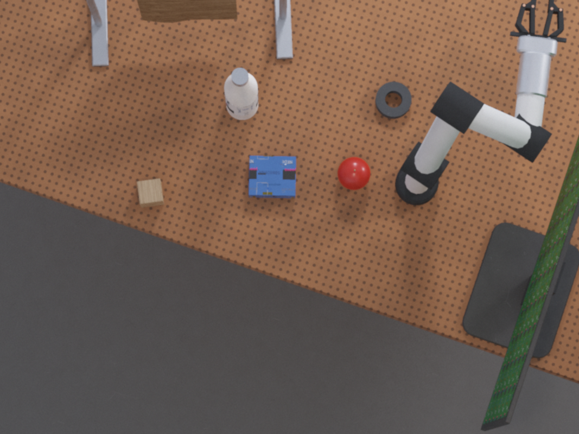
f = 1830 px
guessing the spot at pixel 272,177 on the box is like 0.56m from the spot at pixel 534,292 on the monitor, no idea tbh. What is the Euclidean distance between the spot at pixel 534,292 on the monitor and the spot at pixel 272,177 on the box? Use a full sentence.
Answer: The 3D distance between the spot at pixel 534,292 on the monitor and the spot at pixel 272,177 on the box comes to 0.57m.
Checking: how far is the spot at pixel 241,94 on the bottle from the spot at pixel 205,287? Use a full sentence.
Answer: Between the spot at pixel 241,94 on the bottle and the spot at pixel 205,287, the distance is 0.96m.
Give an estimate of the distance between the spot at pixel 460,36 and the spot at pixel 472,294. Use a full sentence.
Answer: From the spot at pixel 460,36 to the spot at pixel 472,294 it is 0.49m.
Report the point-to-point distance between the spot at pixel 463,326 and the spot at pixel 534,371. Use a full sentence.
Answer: The direct distance between the spot at pixel 463,326 and the spot at pixel 534,371 works out to 0.8m.
